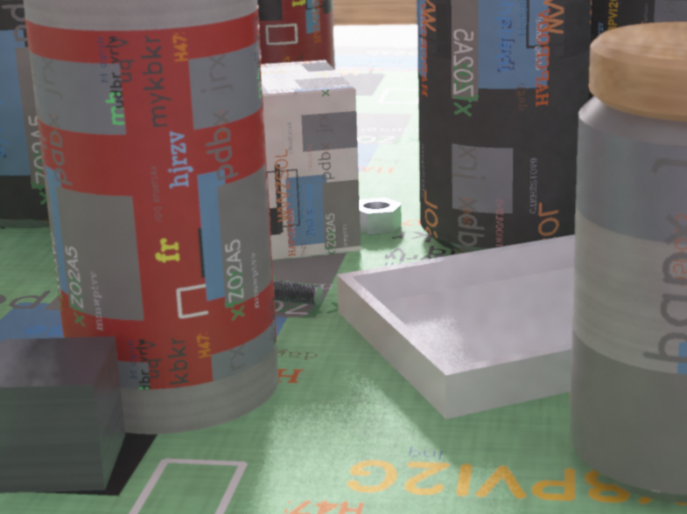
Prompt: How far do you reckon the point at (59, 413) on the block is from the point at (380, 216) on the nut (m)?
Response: 0.229

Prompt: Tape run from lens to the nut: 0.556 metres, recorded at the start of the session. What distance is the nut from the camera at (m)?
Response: 0.556

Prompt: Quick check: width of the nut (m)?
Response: 0.018

